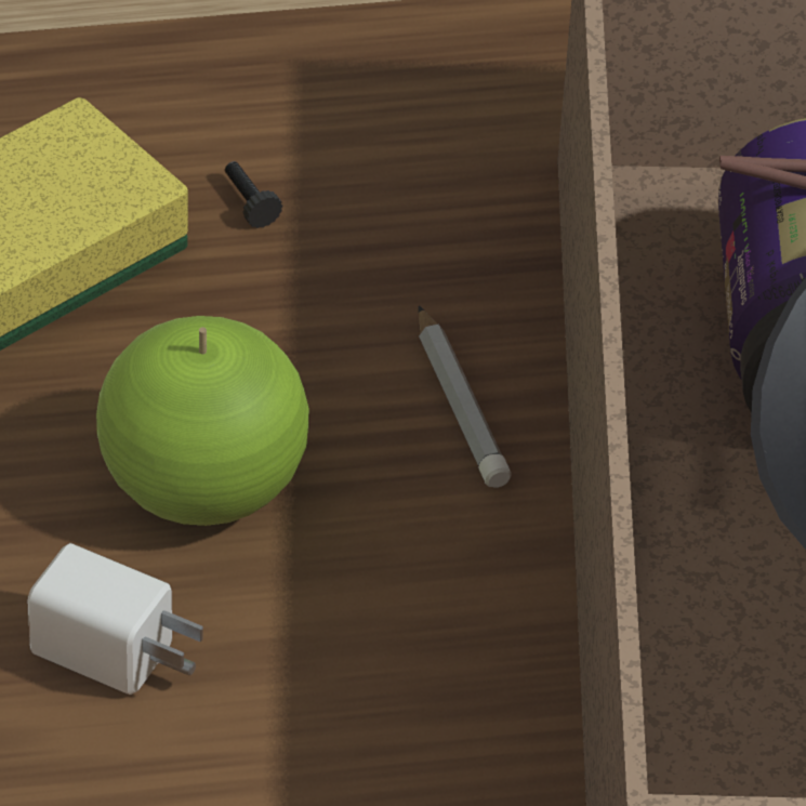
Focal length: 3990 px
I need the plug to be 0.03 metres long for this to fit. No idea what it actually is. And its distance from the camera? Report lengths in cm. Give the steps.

Real size ≈ 5.4 cm
Edge pixels: (32, 589), (183, 653)
Size in the image = √((183 - 32)² + (653 - 589)²) = 164 px
Distance = focal length · real size / size in the image = 3990 · 5.4 / 164 = 131.4 cm
